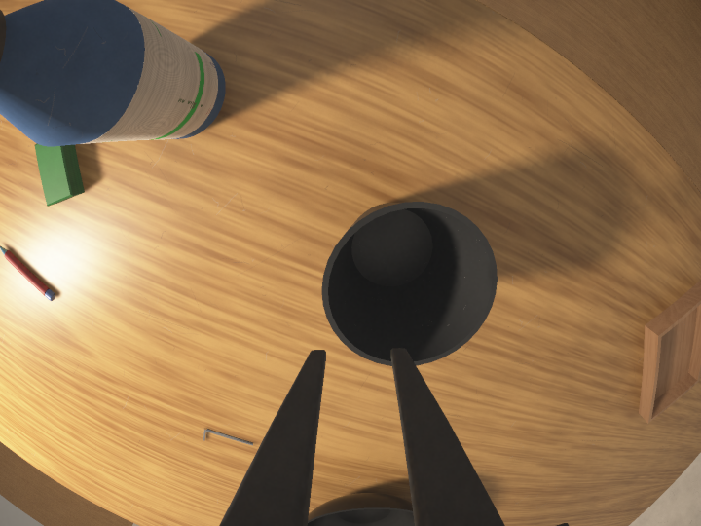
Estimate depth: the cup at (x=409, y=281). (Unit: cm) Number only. 24.2
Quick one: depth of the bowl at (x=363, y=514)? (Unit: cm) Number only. 34.2
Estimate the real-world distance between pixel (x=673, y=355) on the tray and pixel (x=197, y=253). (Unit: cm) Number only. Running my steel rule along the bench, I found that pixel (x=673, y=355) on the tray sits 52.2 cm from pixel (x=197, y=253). 52.2
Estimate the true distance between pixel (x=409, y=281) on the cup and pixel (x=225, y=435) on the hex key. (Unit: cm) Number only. 22.8
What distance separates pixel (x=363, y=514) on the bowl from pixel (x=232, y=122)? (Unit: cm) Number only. 42.5
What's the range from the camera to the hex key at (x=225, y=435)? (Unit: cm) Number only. 29.3
